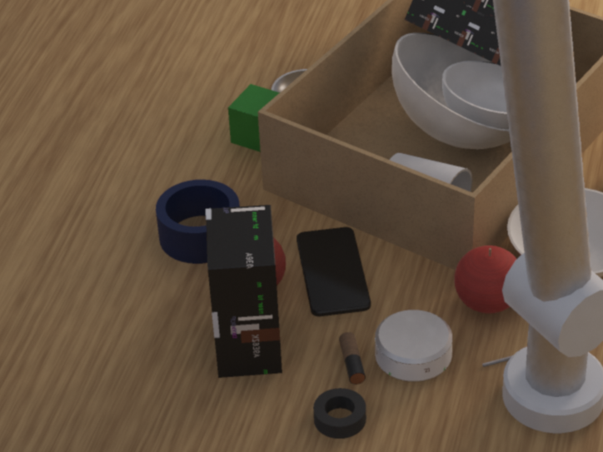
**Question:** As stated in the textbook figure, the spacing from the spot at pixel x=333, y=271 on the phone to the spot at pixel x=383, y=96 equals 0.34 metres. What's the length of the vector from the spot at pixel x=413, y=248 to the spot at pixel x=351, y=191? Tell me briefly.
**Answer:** Straight line: 0.1 metres.

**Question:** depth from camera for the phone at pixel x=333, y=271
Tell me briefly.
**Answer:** The depth is 1.92 metres.

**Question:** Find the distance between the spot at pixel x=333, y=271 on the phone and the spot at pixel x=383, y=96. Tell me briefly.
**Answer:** The stated value is 0.34 metres.

